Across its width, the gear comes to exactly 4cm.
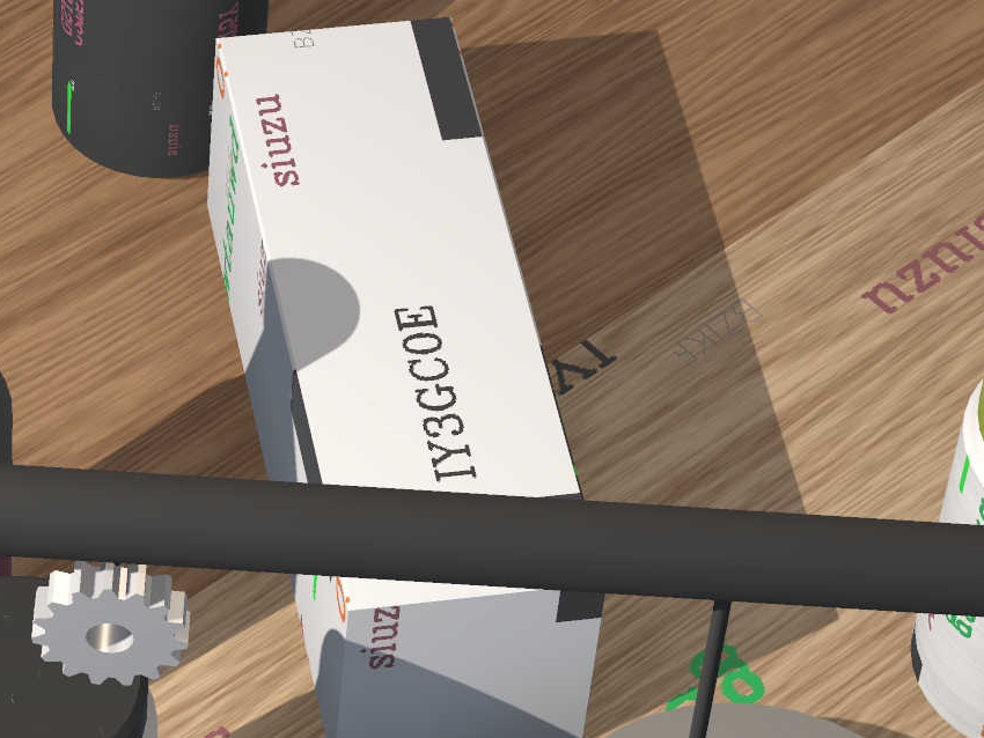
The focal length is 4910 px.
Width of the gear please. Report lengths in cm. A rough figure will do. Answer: 4cm
